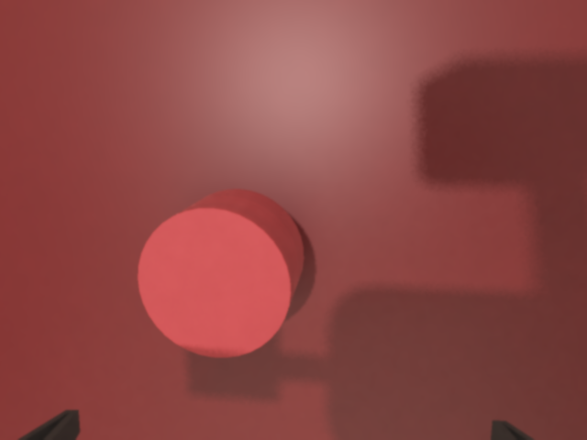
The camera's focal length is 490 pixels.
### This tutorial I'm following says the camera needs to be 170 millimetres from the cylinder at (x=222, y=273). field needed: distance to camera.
159 millimetres.

